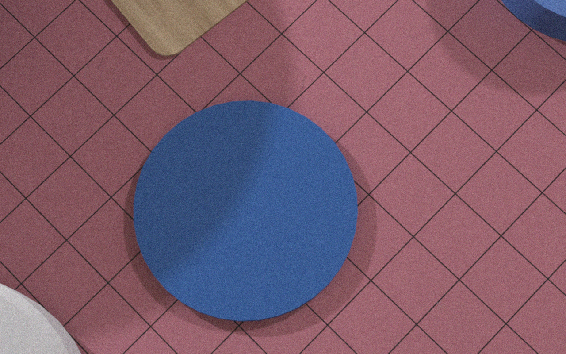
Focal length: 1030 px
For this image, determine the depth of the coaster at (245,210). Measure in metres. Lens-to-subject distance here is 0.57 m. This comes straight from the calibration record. 0.57m.
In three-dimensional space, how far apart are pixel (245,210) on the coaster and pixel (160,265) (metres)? 0.055m.
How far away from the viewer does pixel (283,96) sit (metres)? 0.59m.
